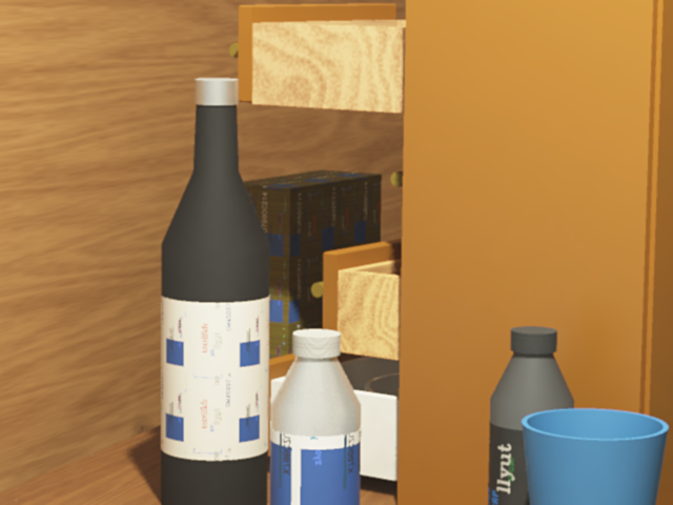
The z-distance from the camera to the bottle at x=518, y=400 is 4.4 ft.
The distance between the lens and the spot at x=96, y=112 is 5.5 ft.
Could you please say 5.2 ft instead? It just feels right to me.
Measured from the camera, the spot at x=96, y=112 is 5.5 ft away.
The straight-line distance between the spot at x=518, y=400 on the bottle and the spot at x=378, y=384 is 1 ft.
